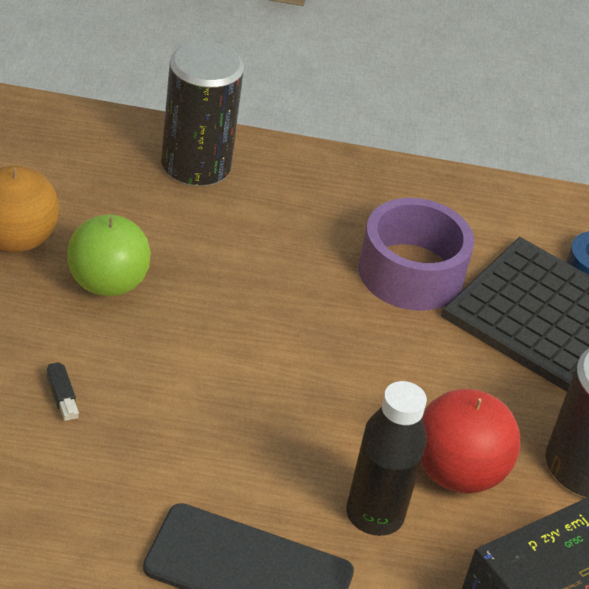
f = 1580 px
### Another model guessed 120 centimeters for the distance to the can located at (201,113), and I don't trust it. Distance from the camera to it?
about 140 centimeters

